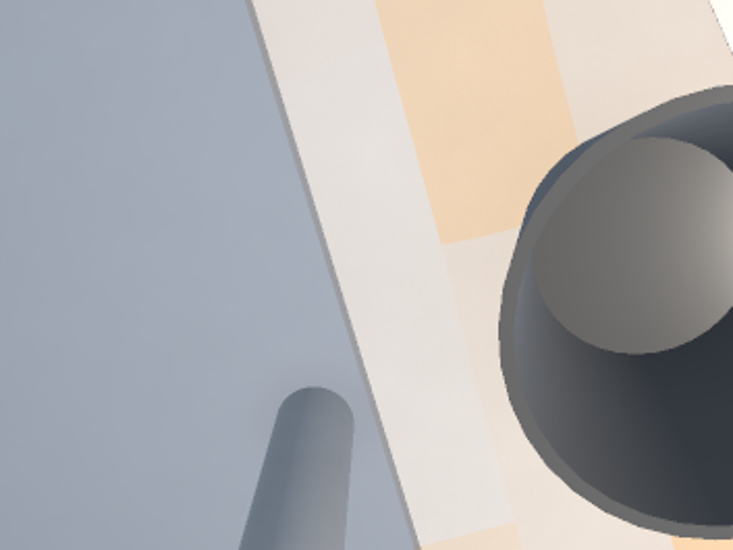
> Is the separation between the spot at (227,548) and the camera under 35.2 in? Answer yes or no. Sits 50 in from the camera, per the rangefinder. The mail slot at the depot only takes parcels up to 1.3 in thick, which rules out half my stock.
No
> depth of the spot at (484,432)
About 11.7 in
